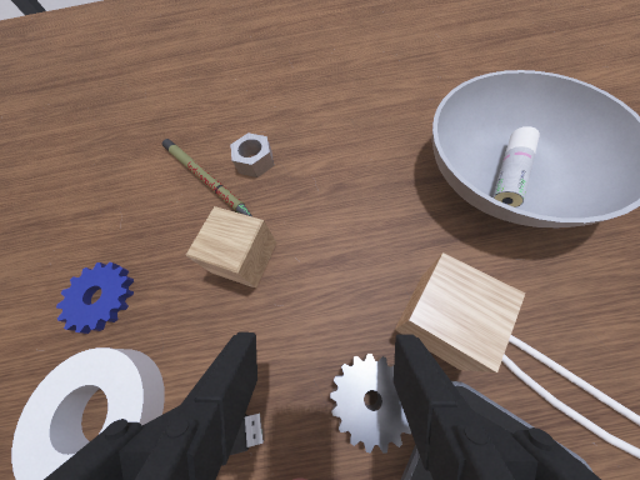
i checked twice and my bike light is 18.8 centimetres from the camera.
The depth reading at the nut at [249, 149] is 23.3 centimetres.
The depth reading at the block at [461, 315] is 12.6 centimetres.
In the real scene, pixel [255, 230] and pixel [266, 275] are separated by 4.1 centimetres, point to point.
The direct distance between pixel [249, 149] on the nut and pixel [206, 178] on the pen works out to 4.6 centimetres.
